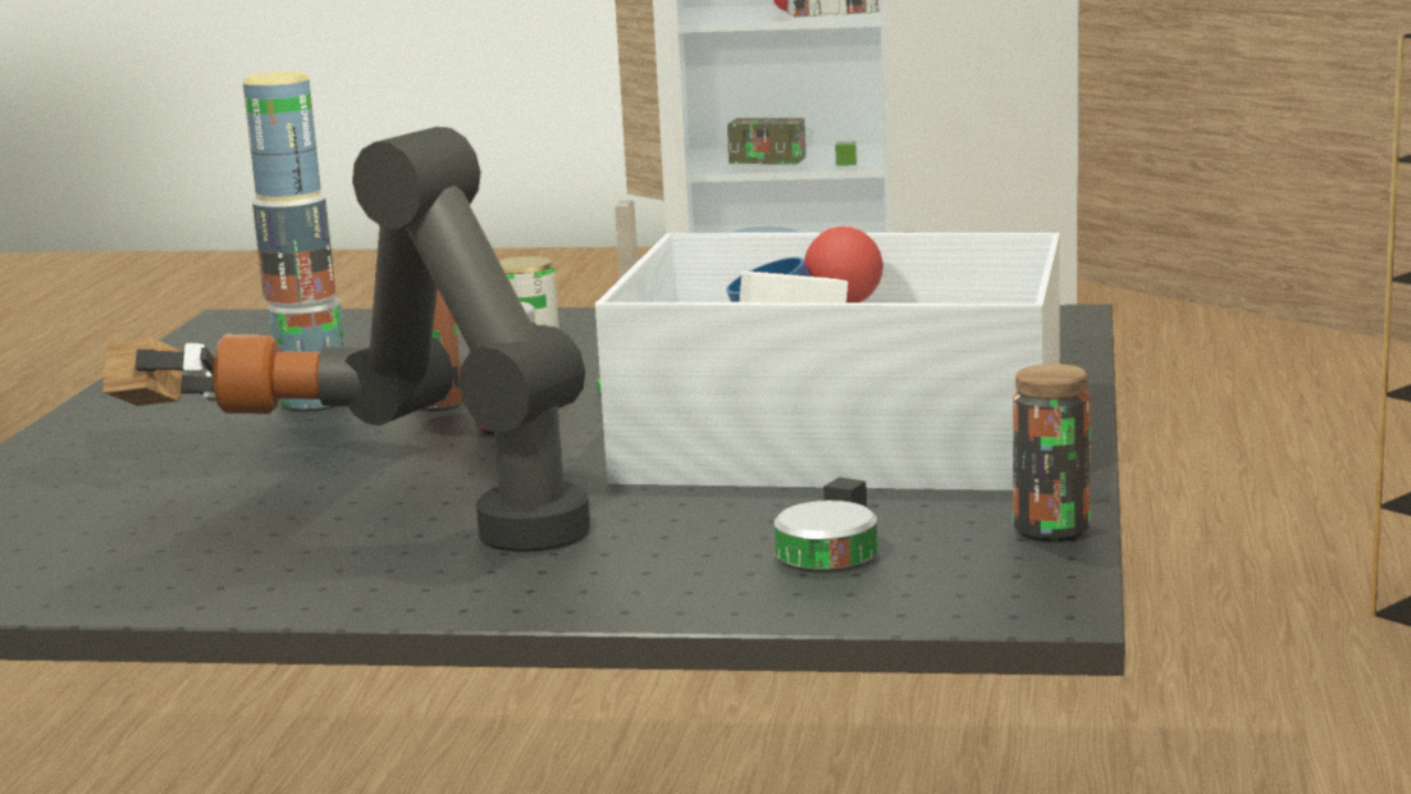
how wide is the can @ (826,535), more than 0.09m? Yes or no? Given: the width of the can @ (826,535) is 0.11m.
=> yes
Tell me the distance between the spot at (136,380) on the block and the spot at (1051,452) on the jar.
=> 1.16m
